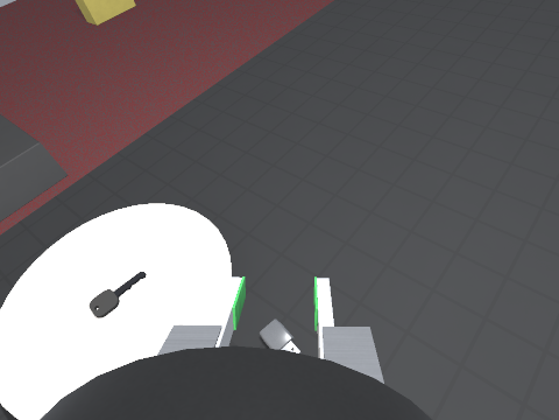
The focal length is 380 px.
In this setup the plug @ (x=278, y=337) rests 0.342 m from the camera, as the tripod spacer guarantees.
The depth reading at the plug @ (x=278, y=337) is 0.342 m.
